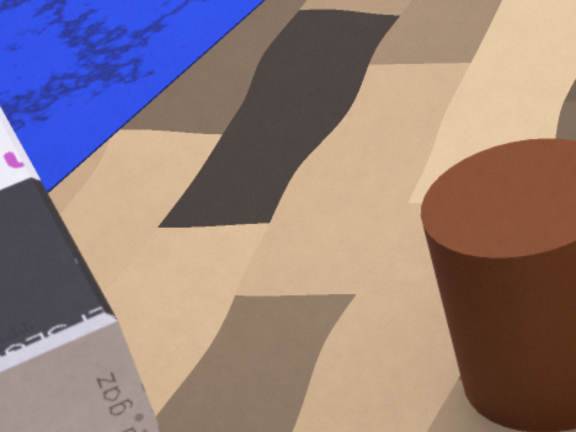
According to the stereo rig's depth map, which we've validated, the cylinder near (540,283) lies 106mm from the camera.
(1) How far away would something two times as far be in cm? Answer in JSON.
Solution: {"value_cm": 21.2}
